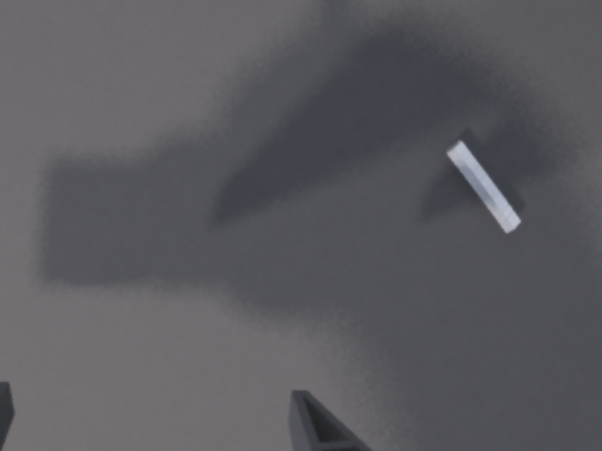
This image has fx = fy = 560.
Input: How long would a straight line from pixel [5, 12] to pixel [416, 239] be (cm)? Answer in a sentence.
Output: The Euclidean distance from pixel [5, 12] to pixel [416, 239] measures 16.3 cm.
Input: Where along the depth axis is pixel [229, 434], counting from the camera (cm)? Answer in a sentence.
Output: The z-distance from the camera to pixel [229, 434] is 17.6 cm.
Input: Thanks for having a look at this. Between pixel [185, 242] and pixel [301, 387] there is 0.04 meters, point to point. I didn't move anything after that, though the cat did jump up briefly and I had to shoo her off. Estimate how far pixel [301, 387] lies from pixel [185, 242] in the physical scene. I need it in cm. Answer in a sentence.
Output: Between pixel [185, 242] and pixel [301, 387], the distance is 4 cm.
